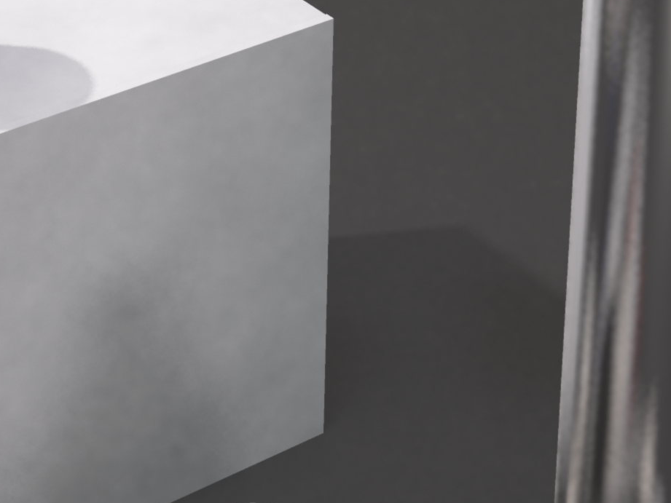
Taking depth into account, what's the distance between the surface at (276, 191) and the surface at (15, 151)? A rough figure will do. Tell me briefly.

I'd say 0.2 metres.

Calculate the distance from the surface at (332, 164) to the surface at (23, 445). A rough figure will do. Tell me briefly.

Approximately 0.5 metres.

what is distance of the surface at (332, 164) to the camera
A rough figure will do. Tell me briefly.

1.8 metres from the camera.

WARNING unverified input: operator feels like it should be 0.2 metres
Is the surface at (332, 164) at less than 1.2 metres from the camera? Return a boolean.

false

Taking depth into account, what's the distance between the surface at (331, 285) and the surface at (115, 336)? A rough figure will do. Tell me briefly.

~0.3 metres

